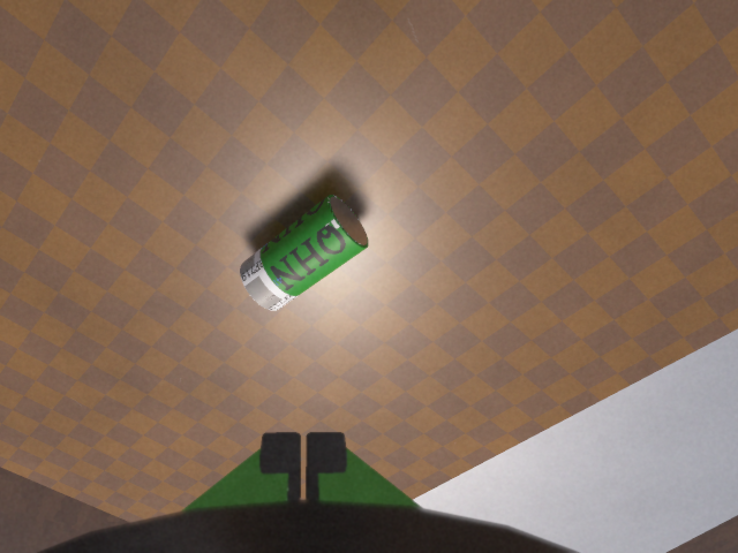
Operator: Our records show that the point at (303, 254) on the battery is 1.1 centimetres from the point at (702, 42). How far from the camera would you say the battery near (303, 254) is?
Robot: 18.5 centimetres.
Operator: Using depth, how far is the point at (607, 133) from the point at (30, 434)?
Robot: 34.9 centimetres.
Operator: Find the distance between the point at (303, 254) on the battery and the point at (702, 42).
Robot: 1.1 centimetres can't be right. It looks like about 15.6 centimetres.
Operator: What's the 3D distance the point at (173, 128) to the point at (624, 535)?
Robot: 39.9 centimetres.
